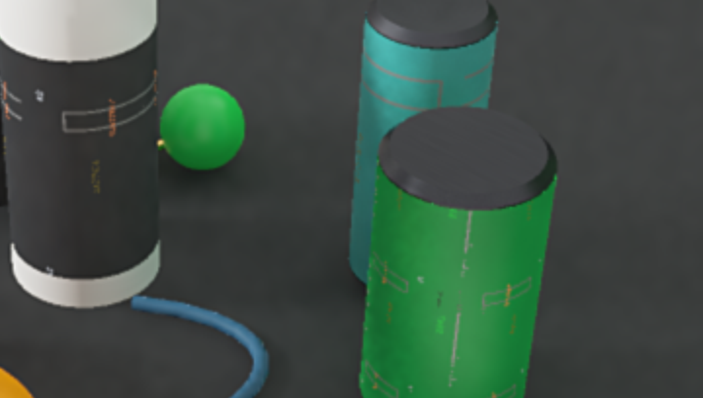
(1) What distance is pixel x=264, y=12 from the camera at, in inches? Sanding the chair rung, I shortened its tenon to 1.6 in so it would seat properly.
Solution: 39.4 in
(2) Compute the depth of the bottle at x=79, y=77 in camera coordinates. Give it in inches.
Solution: 28.1 in
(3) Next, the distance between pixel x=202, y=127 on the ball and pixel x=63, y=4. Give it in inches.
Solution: 6.3 in
